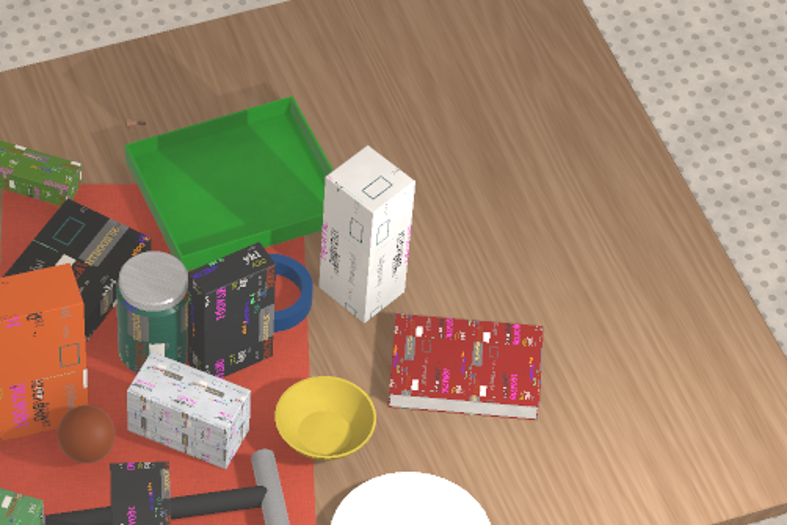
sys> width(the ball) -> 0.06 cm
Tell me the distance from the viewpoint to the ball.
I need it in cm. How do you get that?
0.06 cm can't be right, so I'll go by the picture.
Actual span ~ 6.3 cm
Endpoints: (58, 434), (113, 434)
Apparent span = 113 - 58 = 55 px
Focal length ~ 2930 px
Depth = focal length * actual span / apparent span = 2930 * 6.3 / 55 = 335.6 cm
